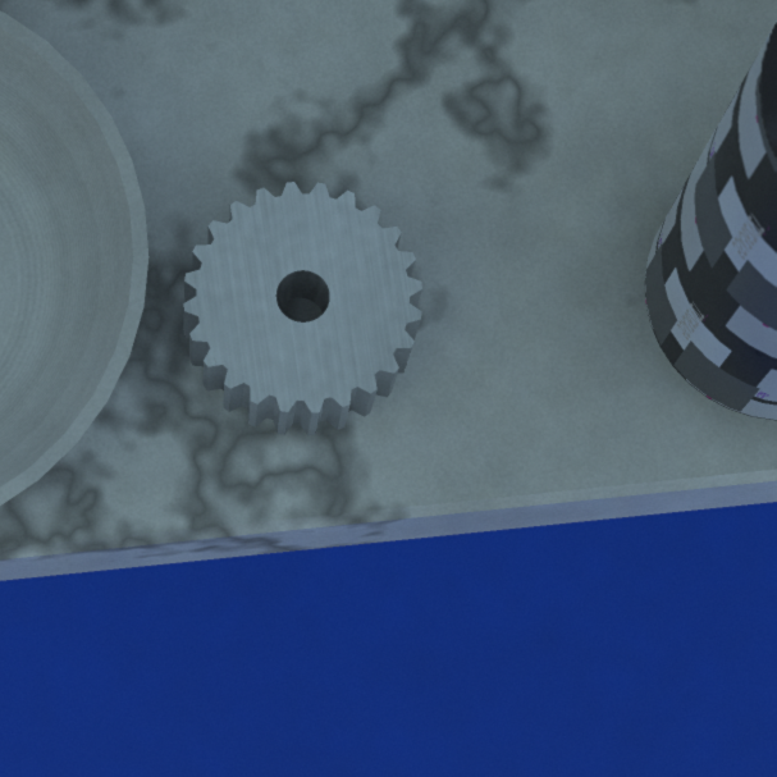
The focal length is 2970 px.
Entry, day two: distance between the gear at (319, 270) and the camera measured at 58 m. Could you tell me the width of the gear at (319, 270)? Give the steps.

58 m can't be right, so I'll go by the picture.
Distance: about 57.9 cm
Opposite edges: (184, 308), (417, 308)
Apparent size = 417 - 184 = 233 px
Actual size = distance * apparent size / focal length = 57.9 * 233 / 2970 = 4.5 cm
